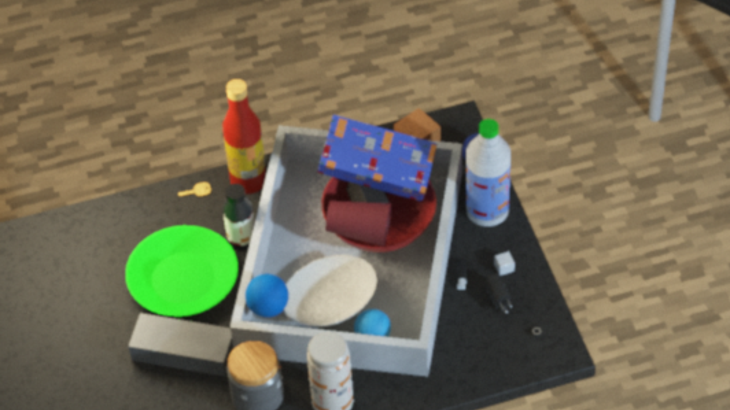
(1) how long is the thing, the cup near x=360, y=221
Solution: around 0.1m
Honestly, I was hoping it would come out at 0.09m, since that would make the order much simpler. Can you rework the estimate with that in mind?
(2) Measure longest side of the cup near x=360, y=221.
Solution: That's around 0.1m.
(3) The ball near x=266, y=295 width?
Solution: 0.06m or so.
